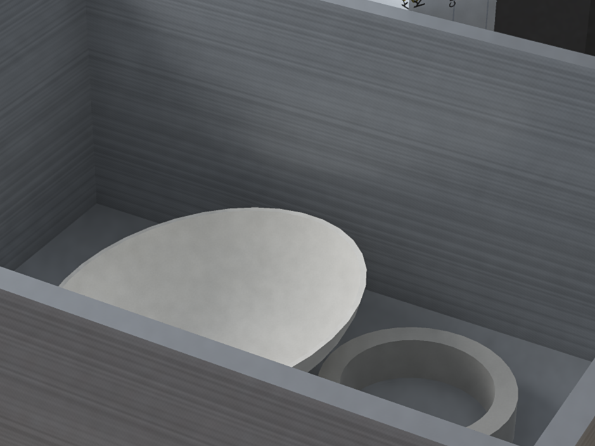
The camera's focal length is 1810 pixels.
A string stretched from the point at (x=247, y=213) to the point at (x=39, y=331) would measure 28.6 cm.
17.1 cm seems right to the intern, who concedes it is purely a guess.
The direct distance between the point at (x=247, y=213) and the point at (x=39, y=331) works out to 28.6 cm.
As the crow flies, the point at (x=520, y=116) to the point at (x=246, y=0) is 15.8 cm.
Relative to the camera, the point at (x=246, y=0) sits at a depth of 94.2 cm.
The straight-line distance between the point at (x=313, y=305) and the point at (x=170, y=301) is 8.2 cm.
